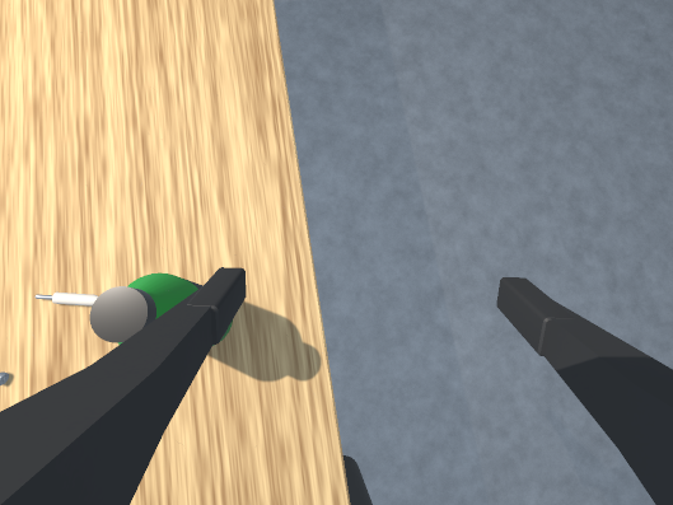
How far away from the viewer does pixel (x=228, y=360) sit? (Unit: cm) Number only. 38.5
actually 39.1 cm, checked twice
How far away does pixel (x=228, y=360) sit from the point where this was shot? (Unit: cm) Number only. 39.1
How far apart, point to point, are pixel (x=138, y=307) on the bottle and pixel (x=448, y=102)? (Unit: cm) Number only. 141
